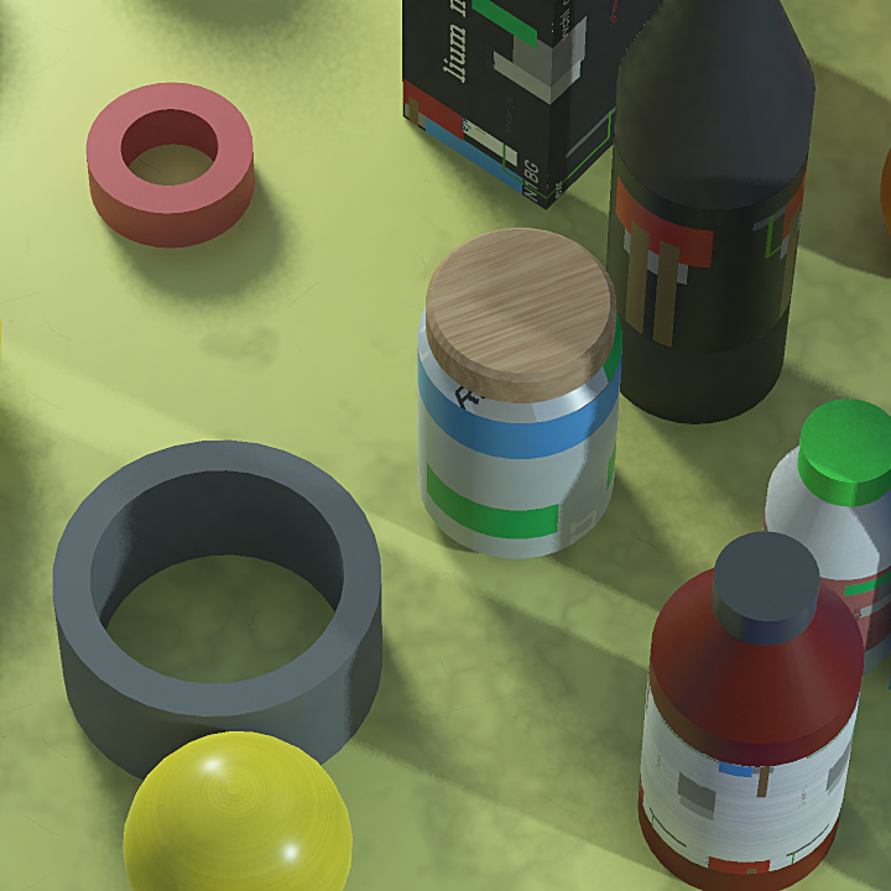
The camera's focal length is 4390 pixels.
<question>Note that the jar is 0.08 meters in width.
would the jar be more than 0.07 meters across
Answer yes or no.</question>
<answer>yes</answer>
